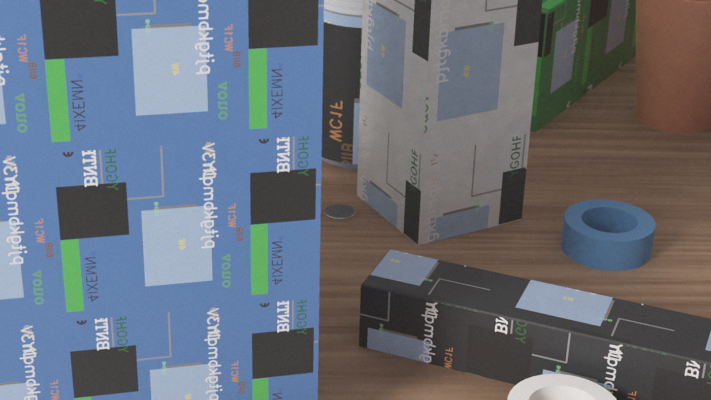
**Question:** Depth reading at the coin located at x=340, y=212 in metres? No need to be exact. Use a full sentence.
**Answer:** Measured from the camera, the coin located at x=340, y=212 is 0.78 m away.

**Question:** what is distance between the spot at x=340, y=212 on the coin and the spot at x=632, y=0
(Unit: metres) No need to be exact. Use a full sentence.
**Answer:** The 3D distance between the spot at x=340, y=212 on the coin and the spot at x=632, y=0 comes to 0.35 m.

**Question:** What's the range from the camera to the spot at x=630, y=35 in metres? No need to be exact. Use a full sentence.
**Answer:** The z-distance from the camera to the spot at x=630, y=35 is 1.01 m.

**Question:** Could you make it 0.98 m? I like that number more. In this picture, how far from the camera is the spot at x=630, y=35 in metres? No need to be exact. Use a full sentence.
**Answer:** The range from the camera to the spot at x=630, y=35 is 1.01 m.

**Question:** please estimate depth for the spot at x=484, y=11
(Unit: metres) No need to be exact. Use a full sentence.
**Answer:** The range from the camera to the spot at x=484, y=11 is 0.7 m.

